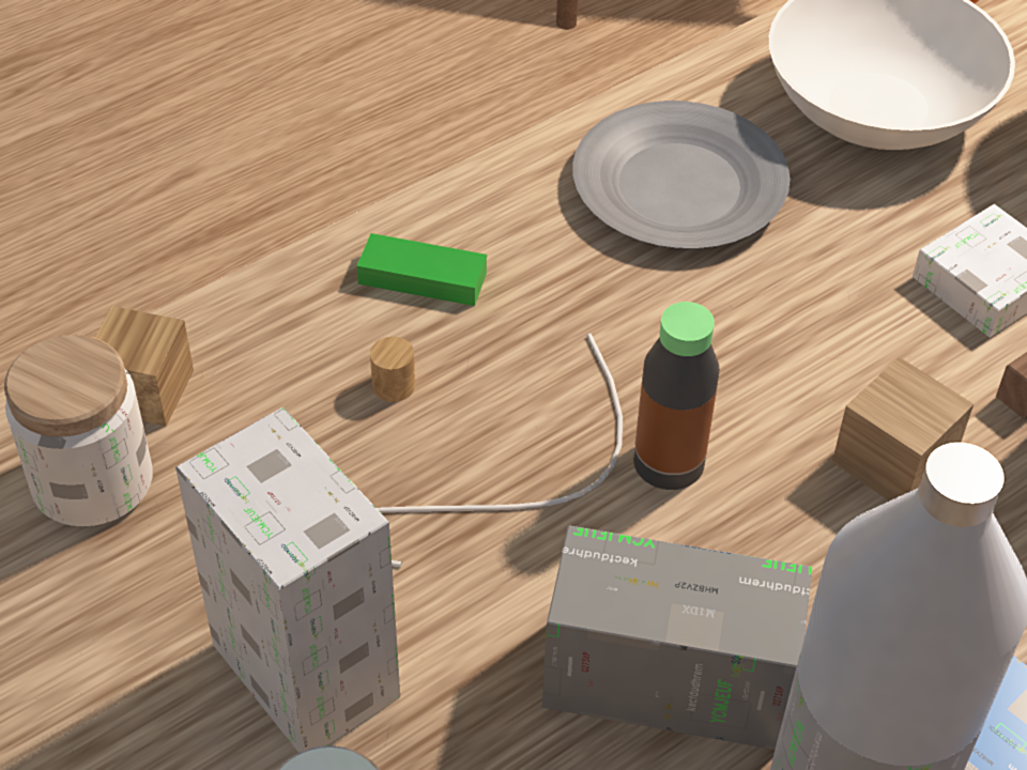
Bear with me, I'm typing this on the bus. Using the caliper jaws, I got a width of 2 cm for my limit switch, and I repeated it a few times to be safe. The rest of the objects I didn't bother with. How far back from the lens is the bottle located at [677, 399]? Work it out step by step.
True span: about 4.3 cm
Opposite edges: (641, 390), (714, 401)
Span in pixels = sqrt((714 - 641)^2 + (401 - 390)^2) = 74 px
Focal length: about 1760 px
Depth = focal length * true span / span in pixels = 1760 * 4.3 / 74 = 102.3 cm
